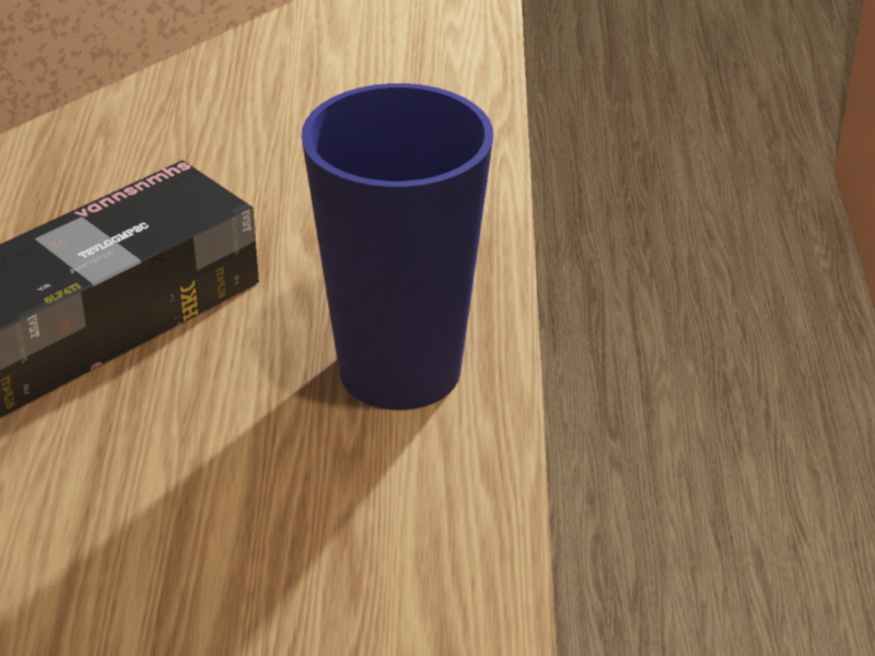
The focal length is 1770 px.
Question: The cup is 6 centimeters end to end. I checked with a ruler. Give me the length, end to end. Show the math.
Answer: Real size ≈ 6.0 cm (from the question)
There's nothing to calculate: the length is 6.0 cm.
